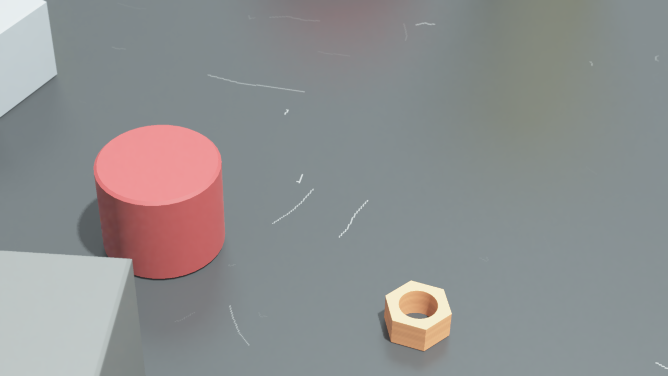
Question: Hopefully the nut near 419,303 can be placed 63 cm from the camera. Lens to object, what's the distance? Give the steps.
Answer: True span ≈ 1.8 cm
Edge pixels: (384, 307), (450, 324)
Span in the image = √((450 − 384)² + (324 − 307)²) = 68 px
Focal length ≈ 1270 px
Distance = focal length × true span / span in the image = 1270 × 1.8 / 68 = 33.6 cm
